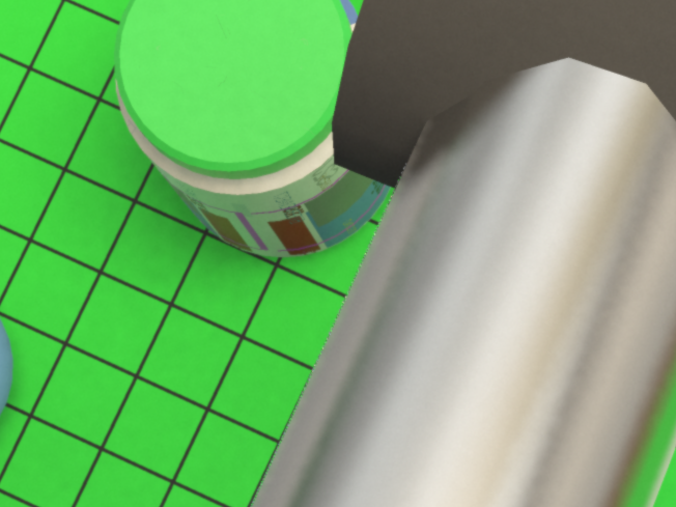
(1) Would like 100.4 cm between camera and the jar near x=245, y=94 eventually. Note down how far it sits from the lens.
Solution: Approximately 87.3 cm
